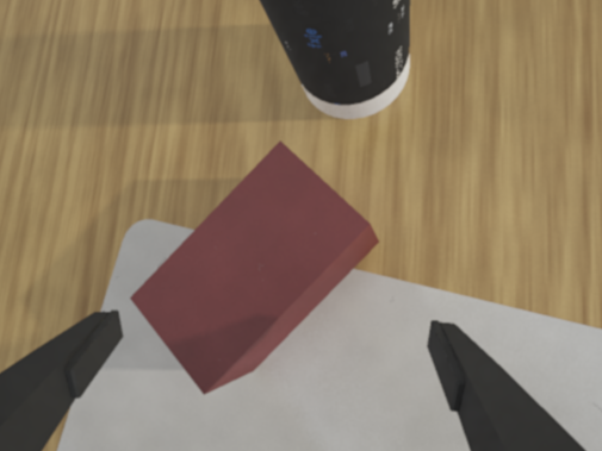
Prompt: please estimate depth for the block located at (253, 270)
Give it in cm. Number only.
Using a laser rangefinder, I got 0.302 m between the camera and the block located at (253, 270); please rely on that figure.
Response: 30.2

